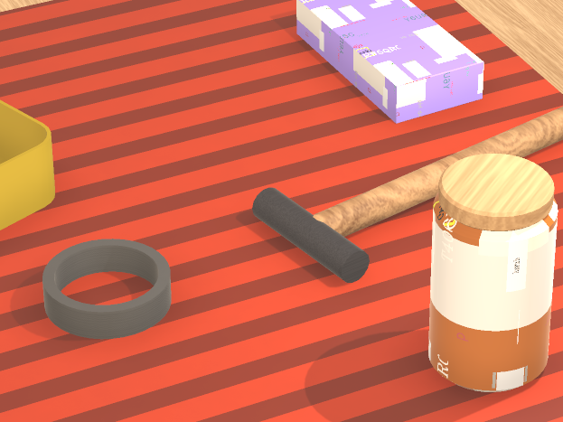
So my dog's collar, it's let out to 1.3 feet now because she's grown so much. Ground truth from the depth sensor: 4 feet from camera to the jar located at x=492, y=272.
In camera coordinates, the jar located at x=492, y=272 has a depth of 4 feet.
